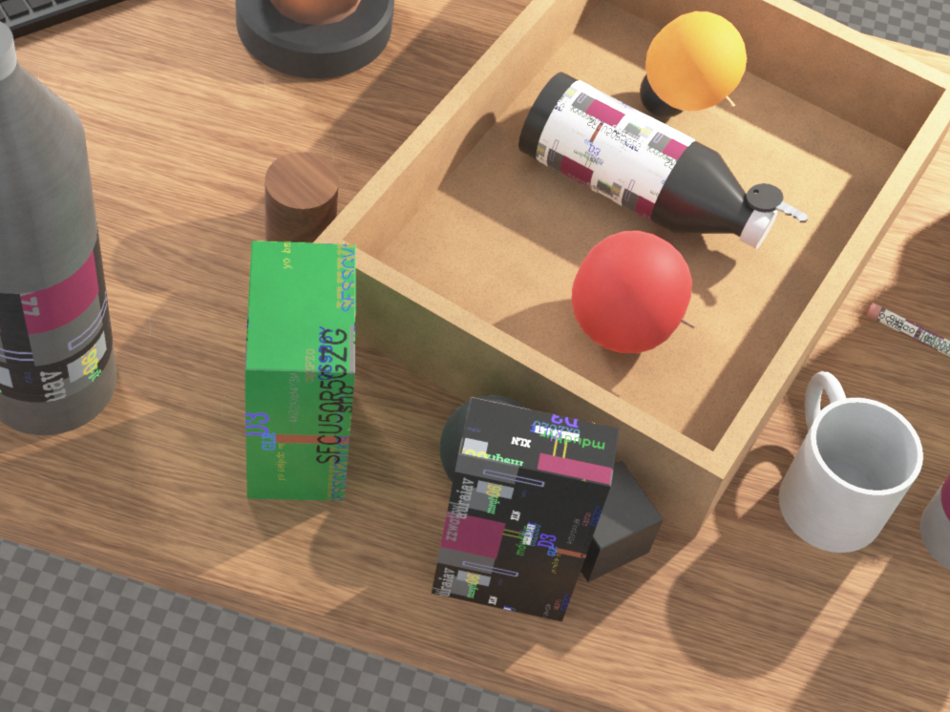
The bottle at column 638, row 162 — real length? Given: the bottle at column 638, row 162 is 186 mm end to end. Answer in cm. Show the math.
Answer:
True size ≈ 18.6 cm, as given
So the length is 18.6 cm.
